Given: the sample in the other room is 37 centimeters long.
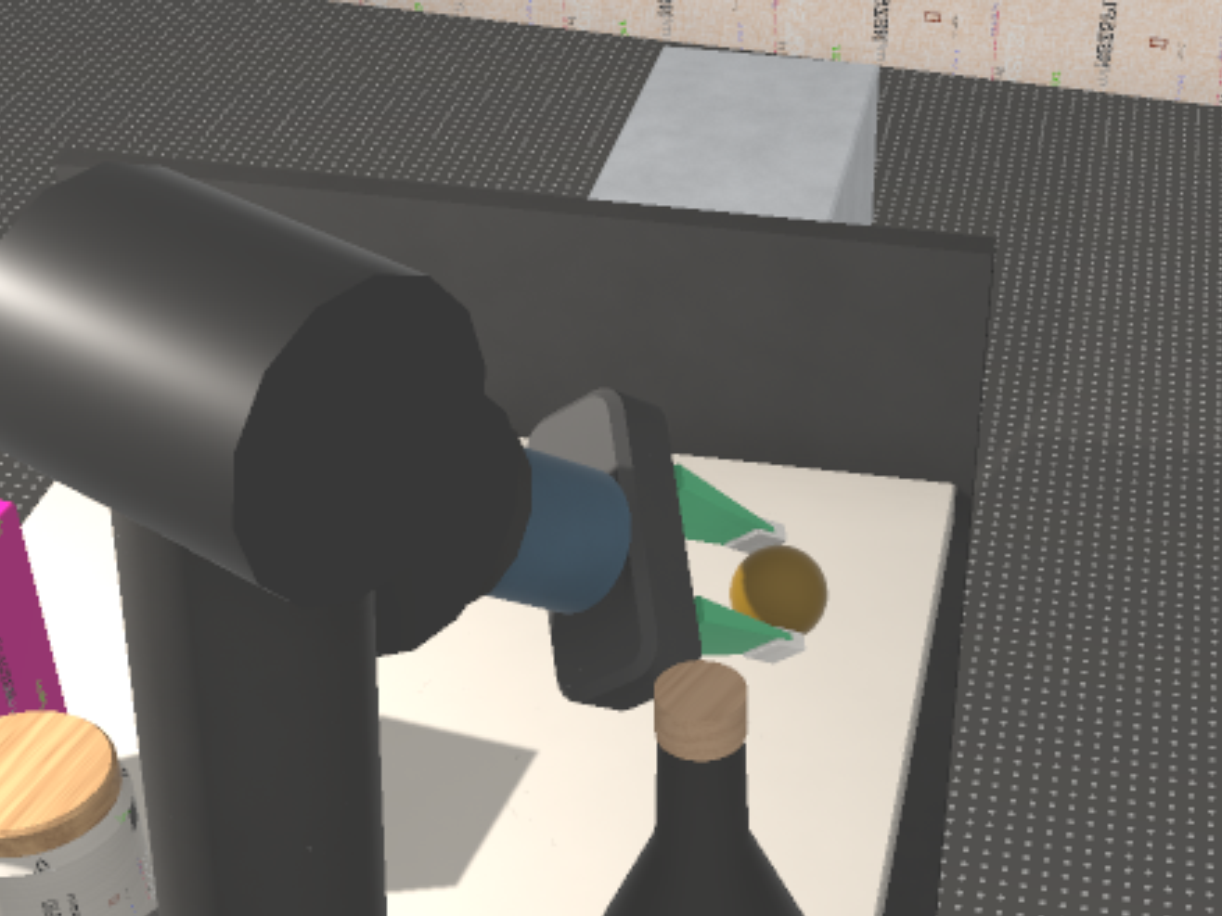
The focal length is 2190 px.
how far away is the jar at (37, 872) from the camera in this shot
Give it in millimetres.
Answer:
Around 865 mm.
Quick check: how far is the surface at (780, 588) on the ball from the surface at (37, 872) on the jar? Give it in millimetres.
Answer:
Around 322 mm.
